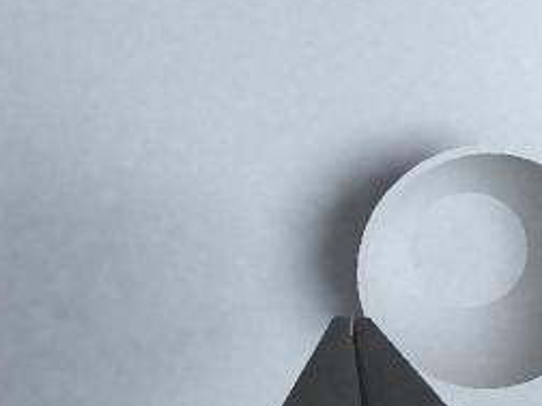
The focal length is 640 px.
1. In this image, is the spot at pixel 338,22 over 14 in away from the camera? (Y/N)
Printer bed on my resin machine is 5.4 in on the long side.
N
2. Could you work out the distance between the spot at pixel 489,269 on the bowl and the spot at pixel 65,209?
approx. 6.3 in
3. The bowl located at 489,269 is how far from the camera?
approx. 9.3 in
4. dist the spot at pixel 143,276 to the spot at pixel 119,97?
approx. 2.7 in
